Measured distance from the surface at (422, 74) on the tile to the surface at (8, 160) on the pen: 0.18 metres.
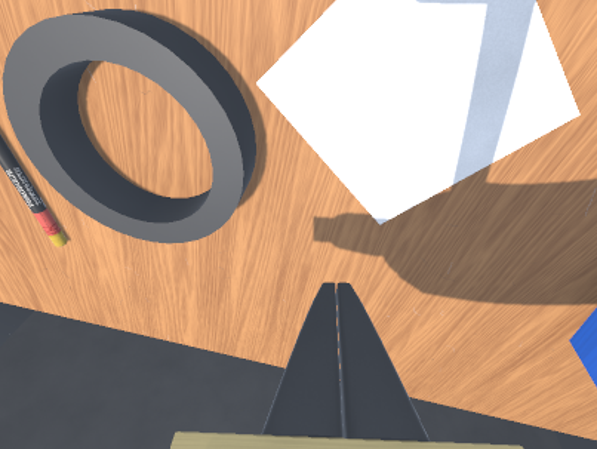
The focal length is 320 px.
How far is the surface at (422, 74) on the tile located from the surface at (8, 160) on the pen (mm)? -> 180 mm
